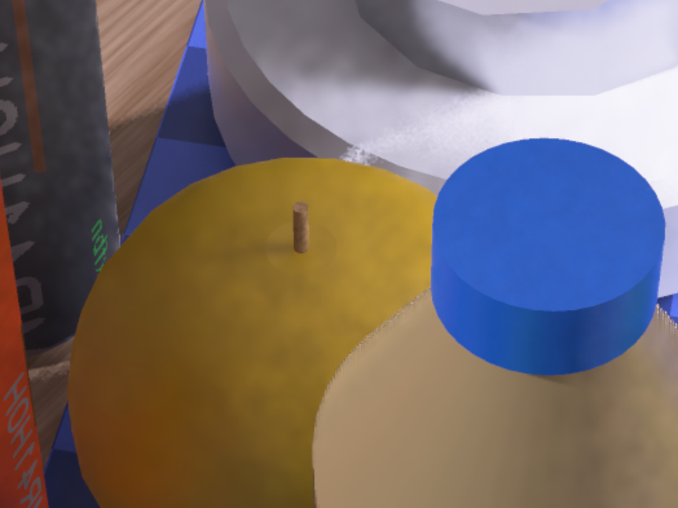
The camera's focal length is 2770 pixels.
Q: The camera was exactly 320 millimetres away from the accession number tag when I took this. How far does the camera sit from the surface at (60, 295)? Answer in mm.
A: Approximately 535 millimetres.
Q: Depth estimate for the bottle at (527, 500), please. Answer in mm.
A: It's roughly 369 millimetres from the lens.
